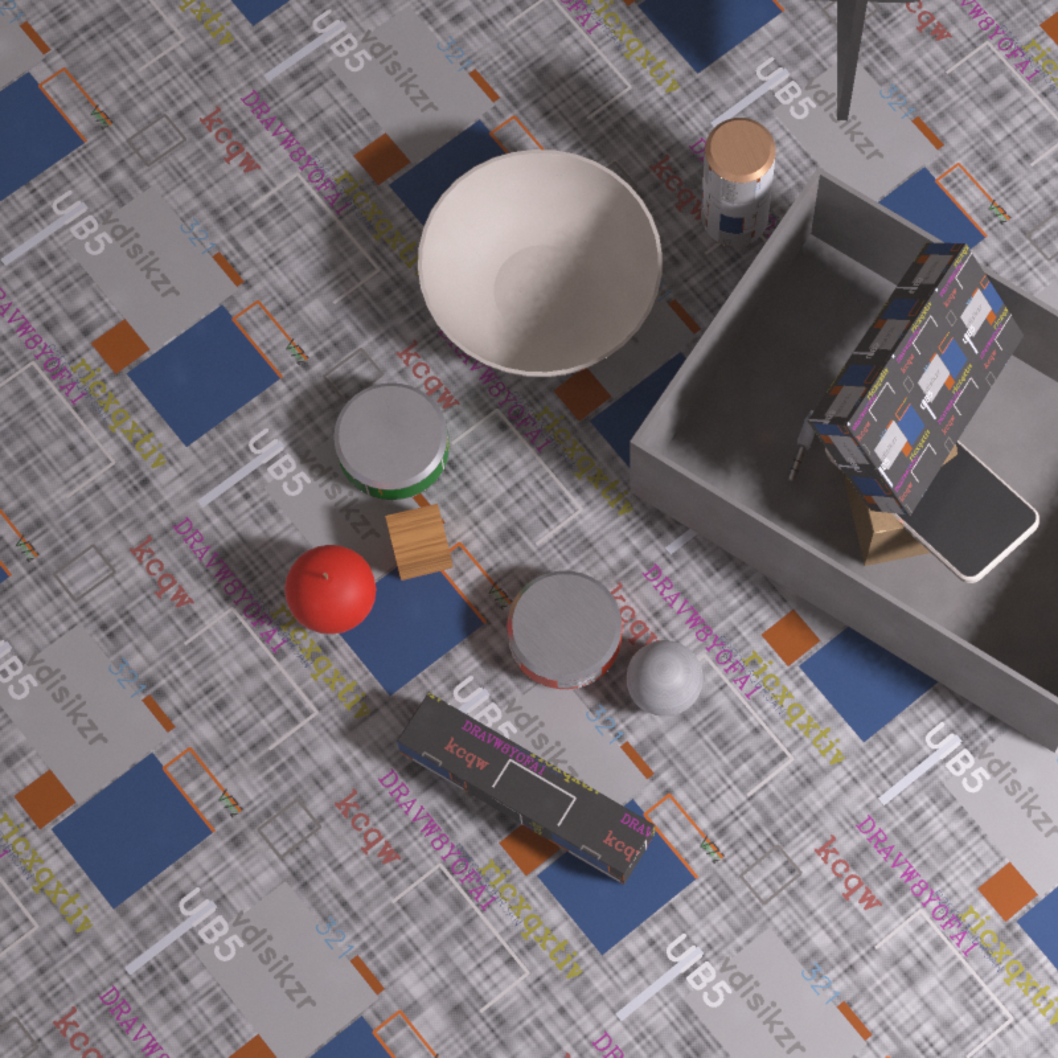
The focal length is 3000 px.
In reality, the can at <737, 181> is 0.05 m wide.
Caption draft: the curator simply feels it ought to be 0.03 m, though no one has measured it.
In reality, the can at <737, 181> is 0.05 m wide.
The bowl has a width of 0.18 m.
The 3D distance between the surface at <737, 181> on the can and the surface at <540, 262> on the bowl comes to 0.2 m.
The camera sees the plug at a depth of 2.3 m.
